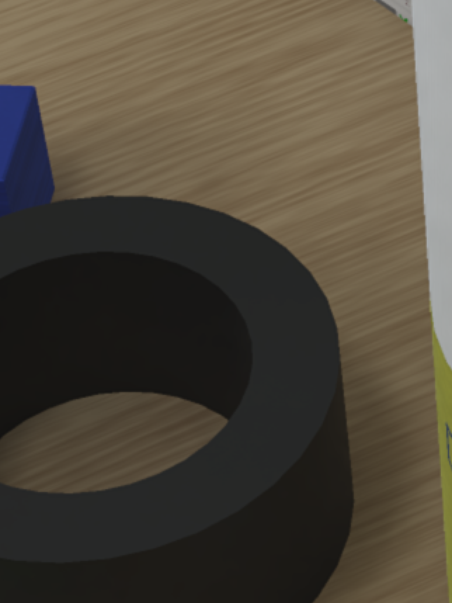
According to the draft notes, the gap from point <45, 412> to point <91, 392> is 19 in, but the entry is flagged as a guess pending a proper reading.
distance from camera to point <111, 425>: 26.2 in
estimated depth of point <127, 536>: 22.6 in
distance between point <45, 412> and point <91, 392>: 0.5 in
